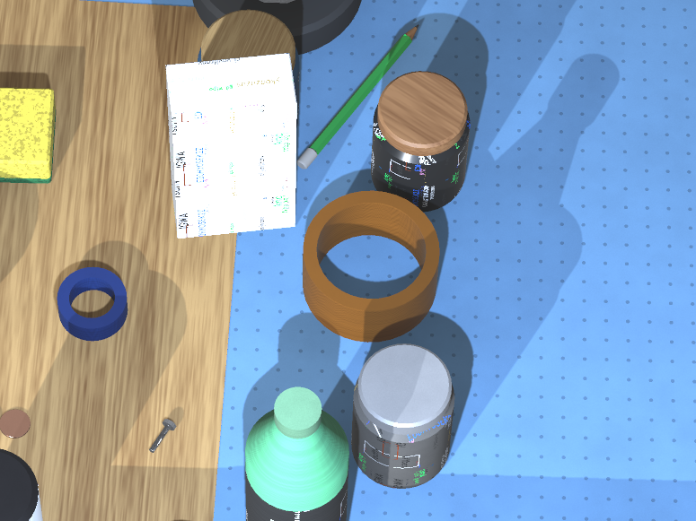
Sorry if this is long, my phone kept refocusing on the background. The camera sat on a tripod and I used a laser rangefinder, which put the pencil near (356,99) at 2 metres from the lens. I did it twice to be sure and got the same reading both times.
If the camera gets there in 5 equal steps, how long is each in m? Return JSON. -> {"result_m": 0.4}
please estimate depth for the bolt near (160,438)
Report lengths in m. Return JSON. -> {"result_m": 1.9}
